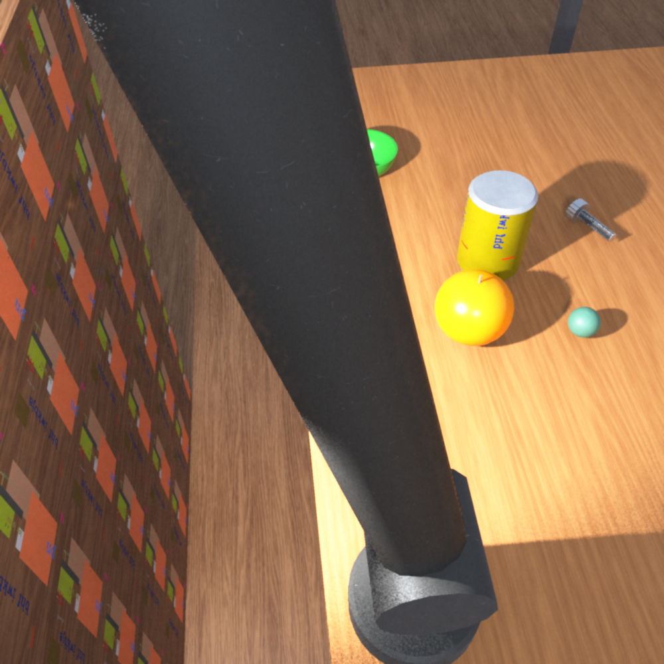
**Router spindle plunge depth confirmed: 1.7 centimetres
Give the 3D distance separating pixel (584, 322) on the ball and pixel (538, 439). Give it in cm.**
14.4

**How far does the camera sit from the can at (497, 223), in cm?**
72.1

